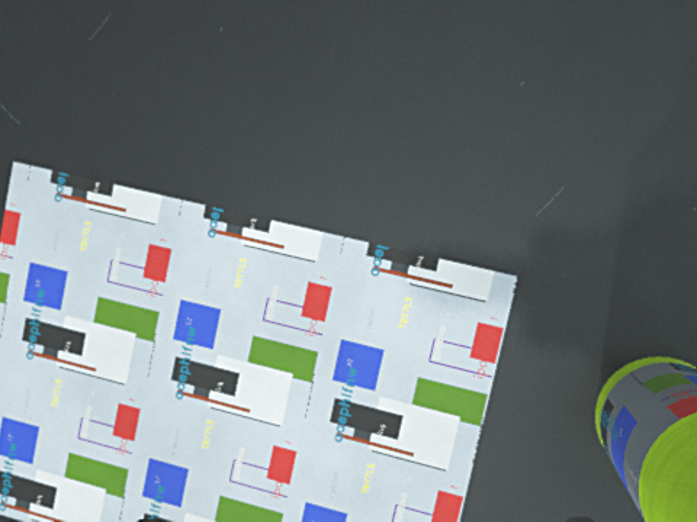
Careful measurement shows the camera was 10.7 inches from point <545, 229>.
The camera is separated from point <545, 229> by 10.7 inches.
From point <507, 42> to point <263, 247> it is 5 inches.
